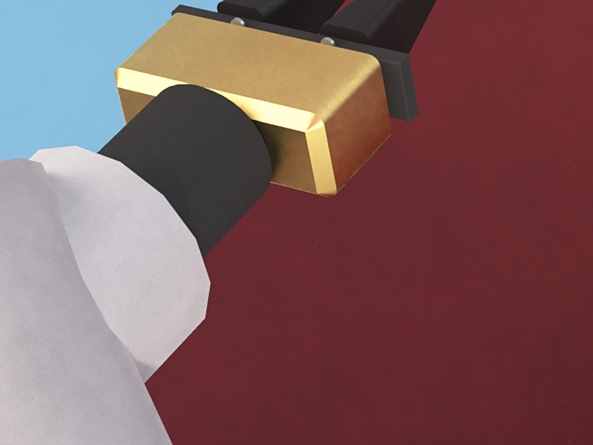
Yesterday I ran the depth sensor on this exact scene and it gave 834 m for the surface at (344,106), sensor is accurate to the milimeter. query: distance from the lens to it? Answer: That 834 m doesn't fit this picture. I'd estimate 834mm.
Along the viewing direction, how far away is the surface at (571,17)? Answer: The surface at (571,17) sits about 2160mm away.
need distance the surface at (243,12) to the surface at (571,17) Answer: About 1302mm.
